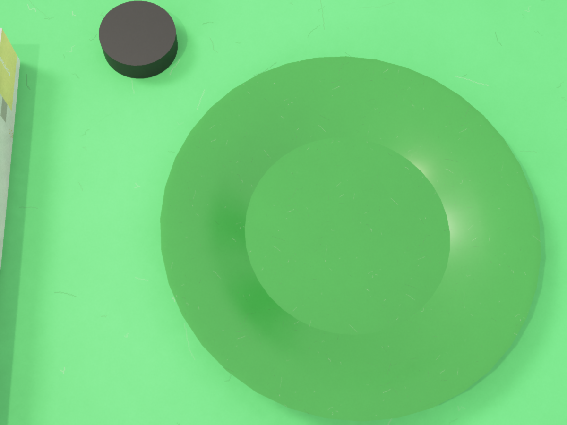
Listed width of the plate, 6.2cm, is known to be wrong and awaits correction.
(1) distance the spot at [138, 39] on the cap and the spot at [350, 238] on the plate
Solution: 14.1cm.
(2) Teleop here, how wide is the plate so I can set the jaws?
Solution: 16.7cm.
